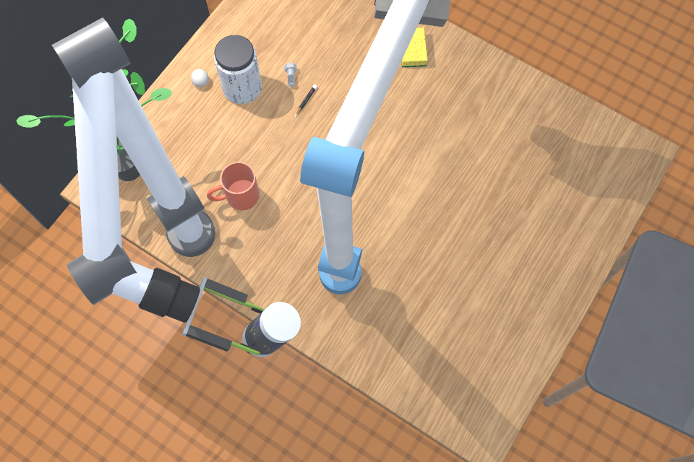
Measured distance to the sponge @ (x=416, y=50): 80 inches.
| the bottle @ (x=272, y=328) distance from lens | 54.2 inches. |
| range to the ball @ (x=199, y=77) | 78.4 inches. |
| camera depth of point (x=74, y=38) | 49.5 inches. |
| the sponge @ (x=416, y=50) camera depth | 80 inches. |
